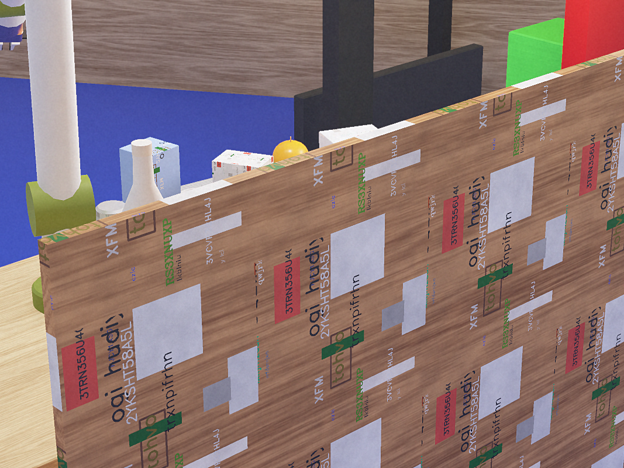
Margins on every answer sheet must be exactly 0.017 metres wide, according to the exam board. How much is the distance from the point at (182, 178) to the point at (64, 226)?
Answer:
2.39 metres
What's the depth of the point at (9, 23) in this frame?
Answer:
2.37 metres
